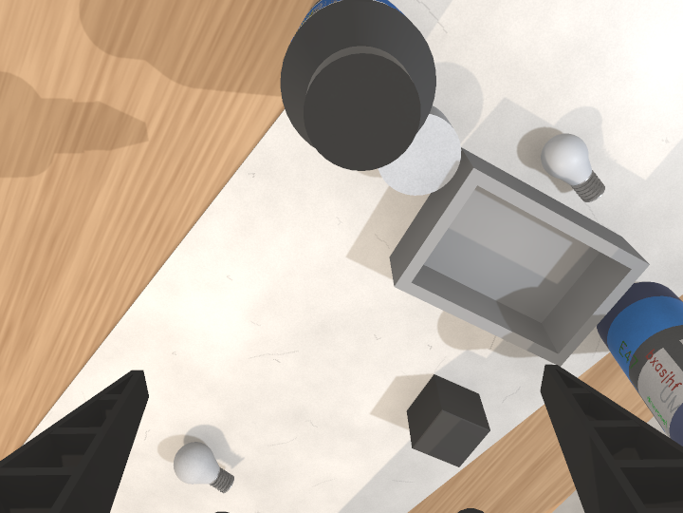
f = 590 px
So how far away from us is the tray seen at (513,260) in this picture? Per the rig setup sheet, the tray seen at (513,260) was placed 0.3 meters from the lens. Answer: 0.3 meters
